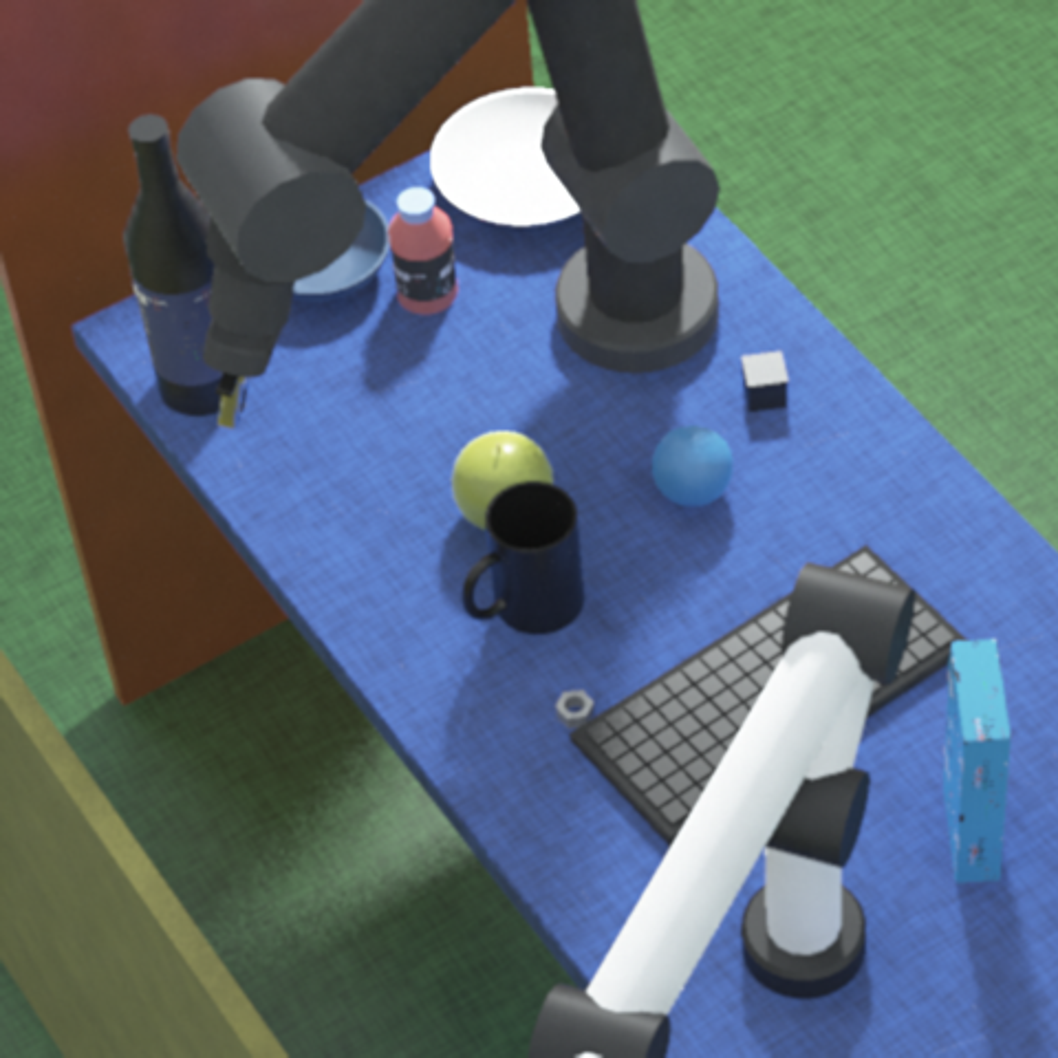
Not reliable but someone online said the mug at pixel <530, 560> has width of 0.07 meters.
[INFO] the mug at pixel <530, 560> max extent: 0.12 meters
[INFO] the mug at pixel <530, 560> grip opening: 0.08 meters
